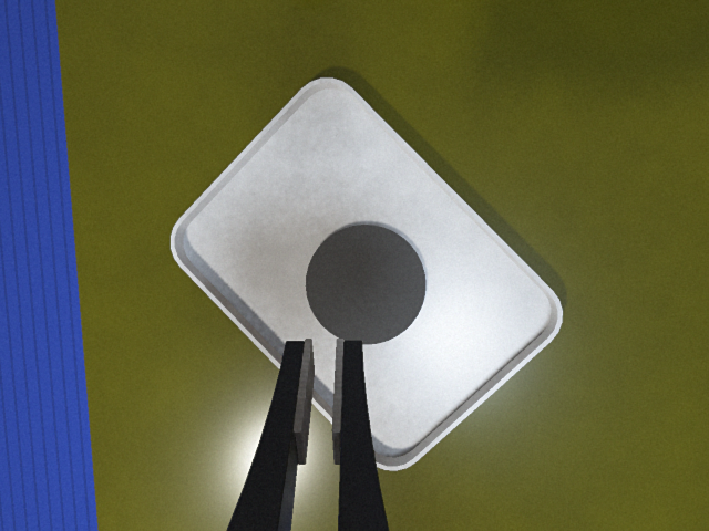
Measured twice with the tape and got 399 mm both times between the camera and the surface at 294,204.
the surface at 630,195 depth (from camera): 375 mm.
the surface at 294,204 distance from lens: 399 mm.
